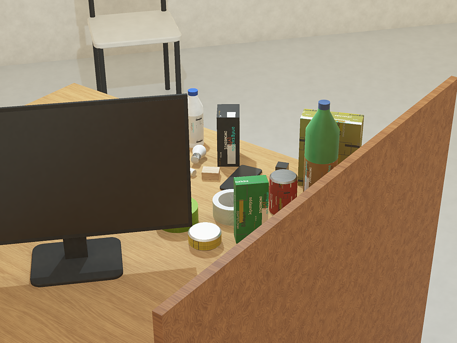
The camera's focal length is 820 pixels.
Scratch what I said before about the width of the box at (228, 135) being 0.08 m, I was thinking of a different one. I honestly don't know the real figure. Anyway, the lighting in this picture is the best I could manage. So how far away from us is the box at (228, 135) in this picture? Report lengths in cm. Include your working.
Actual size ≈ 6.4 cm
Edges: (217, 135), (239, 135)
Size in the image = 239 − 217 = 22 px
Depth = focal length × actual size / size in the image = 820 × 6.4 / 22 = 238.5 cm
